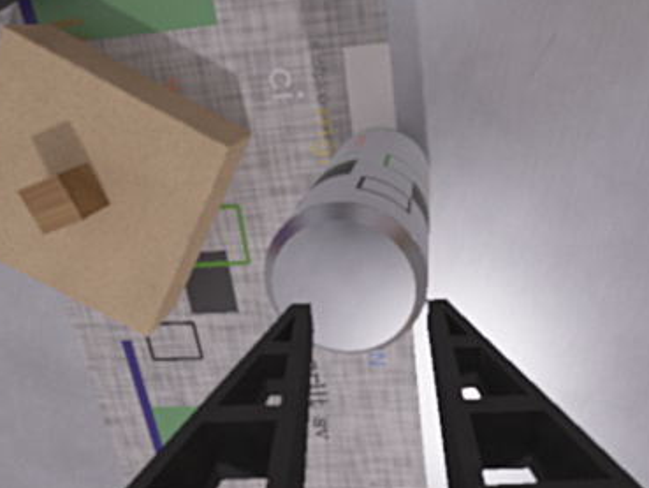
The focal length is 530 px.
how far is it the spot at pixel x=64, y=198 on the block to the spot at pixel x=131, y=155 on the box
3.6 cm.

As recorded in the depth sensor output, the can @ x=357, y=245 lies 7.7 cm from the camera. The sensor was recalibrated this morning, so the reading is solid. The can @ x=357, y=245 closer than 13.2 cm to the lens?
Yep.

